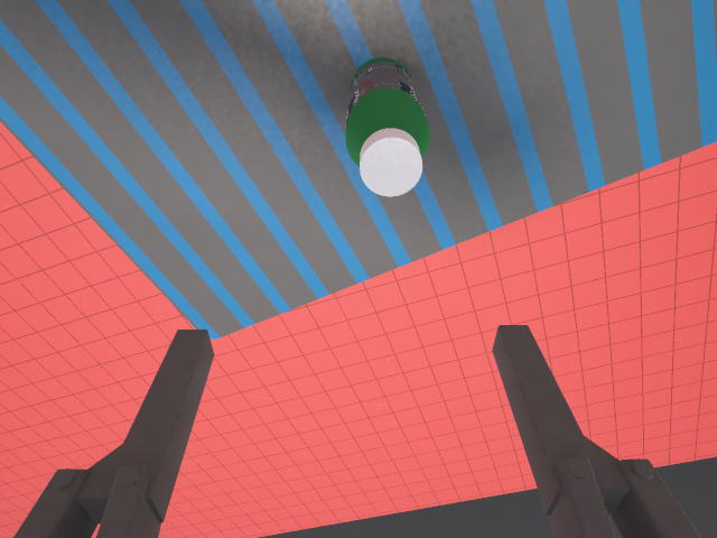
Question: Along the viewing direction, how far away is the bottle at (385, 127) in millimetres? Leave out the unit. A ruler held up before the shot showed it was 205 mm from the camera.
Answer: 205

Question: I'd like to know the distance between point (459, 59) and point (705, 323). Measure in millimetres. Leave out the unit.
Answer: 325

